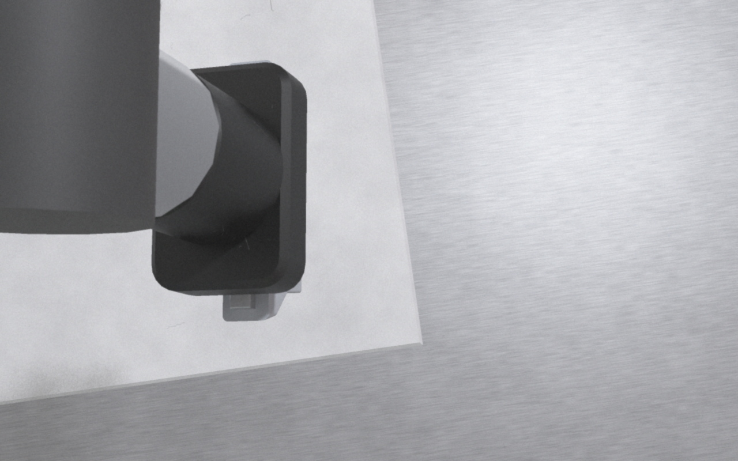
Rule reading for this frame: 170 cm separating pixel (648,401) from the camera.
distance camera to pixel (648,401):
170 cm.
